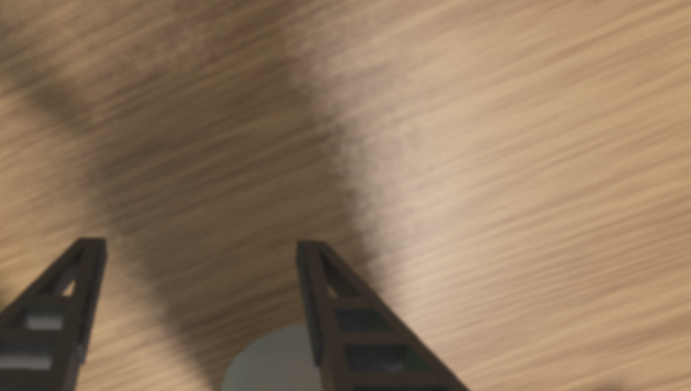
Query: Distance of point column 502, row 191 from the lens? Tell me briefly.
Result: Roughly 15.8 centimeters from the viewpoint.
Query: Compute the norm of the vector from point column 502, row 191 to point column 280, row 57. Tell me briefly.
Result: Around 6.2 centimeters, point to point.
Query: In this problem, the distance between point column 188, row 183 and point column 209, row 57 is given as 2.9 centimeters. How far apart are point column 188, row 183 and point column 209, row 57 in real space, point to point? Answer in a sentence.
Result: It's 2.9 centimeters, as stated.
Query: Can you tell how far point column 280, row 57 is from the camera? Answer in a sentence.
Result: That's 12.7 centimeters.
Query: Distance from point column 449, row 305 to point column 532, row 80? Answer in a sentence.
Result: I get 6 centimeters.
